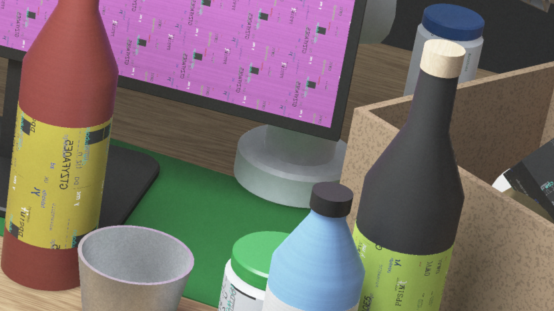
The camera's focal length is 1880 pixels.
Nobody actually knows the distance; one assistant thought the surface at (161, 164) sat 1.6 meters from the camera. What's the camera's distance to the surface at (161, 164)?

1.8 meters.

